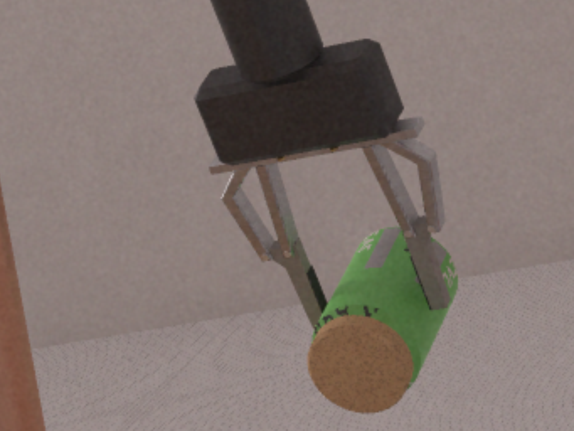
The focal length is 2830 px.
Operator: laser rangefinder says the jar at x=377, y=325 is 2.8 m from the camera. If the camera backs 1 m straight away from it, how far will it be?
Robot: It works out to 3.8 m.
